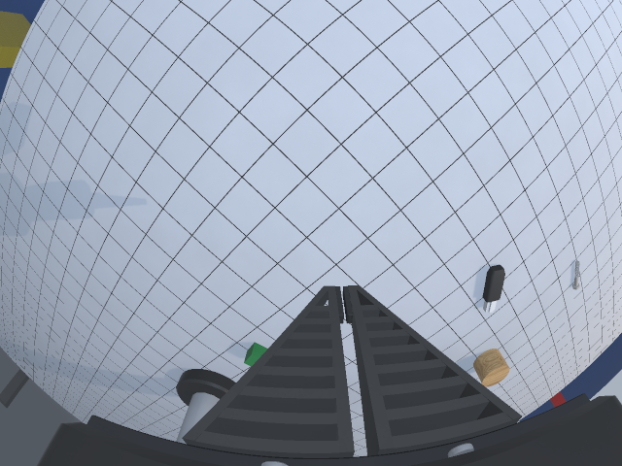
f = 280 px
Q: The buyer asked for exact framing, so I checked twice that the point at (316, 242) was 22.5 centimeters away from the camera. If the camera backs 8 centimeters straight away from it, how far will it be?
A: It works out to 30.5 centimeters.
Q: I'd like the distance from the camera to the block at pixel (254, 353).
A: Depth: 25.8 centimeters.
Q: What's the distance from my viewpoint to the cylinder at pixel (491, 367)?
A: 25.6 centimeters.
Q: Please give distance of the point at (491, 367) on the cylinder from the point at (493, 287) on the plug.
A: It comes to 11.5 centimeters.
